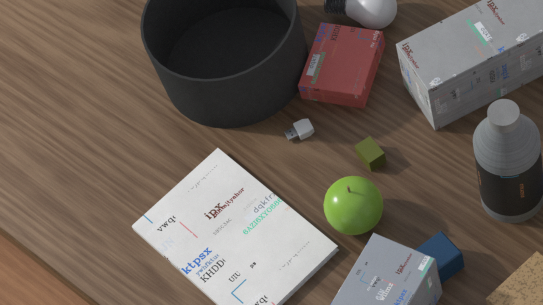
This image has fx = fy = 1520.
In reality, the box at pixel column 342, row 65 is 0.08 meters wide.
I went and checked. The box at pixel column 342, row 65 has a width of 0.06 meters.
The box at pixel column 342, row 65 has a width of 0.06 meters.
